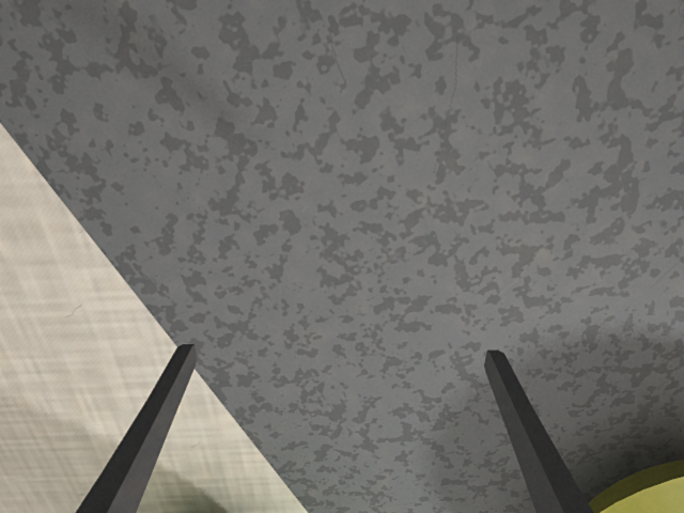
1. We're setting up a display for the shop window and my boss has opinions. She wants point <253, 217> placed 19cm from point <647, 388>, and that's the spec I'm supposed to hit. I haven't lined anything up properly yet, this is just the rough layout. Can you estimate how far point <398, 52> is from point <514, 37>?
About 2.5cm
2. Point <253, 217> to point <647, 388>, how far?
About 13.5cm
